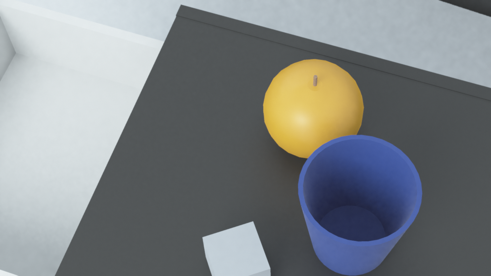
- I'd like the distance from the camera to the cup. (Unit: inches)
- 25.2 inches
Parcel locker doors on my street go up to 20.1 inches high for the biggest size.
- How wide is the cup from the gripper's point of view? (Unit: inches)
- 2.9 inches
